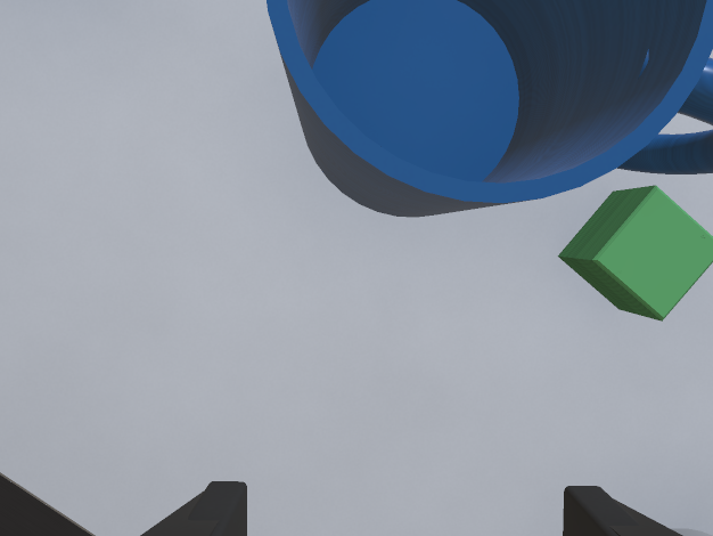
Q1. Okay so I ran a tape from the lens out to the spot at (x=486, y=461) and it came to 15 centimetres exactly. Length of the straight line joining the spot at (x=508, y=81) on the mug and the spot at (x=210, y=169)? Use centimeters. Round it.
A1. 7 centimetres

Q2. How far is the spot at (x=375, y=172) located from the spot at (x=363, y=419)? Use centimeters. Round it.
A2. 9 centimetres

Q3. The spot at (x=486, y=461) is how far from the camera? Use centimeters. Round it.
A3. 15 centimetres

